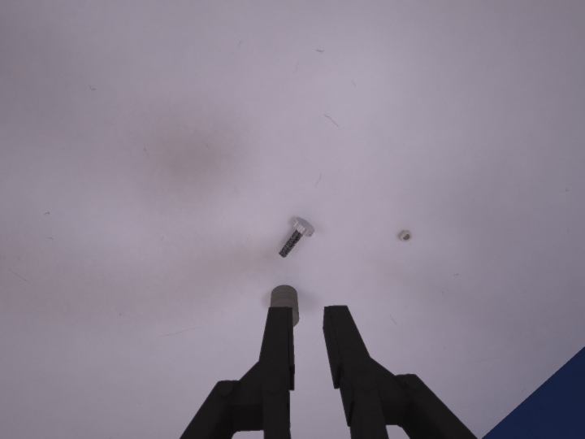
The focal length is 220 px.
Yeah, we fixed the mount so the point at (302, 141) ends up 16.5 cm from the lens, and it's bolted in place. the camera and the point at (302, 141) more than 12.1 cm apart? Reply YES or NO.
YES
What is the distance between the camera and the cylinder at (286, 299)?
20.3 cm from the camera.
